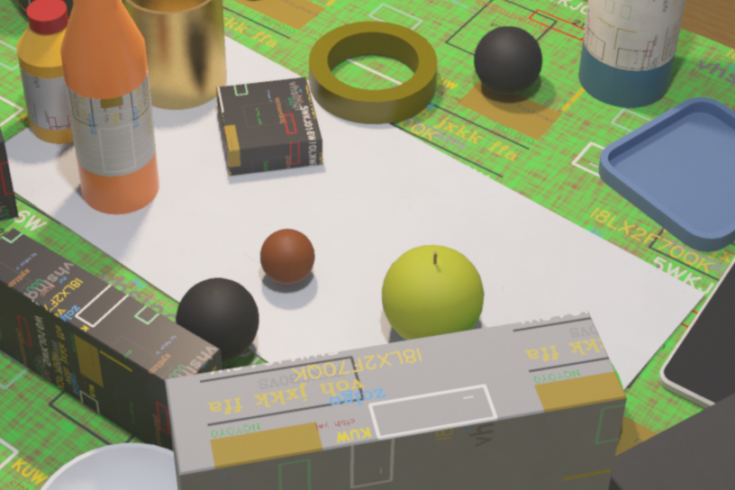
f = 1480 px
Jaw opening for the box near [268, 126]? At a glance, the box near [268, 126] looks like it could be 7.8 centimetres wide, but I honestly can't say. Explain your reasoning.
Depth ≈ 115.5 cm
Opposite edges: (221, 131), (316, 119)
Apparent size = √((316 - 221)² + (131 - 119)²) = 96 px
Real size = depth × apparent size / focal length = 115.5 × 96 / 1480 = 7.5 cm
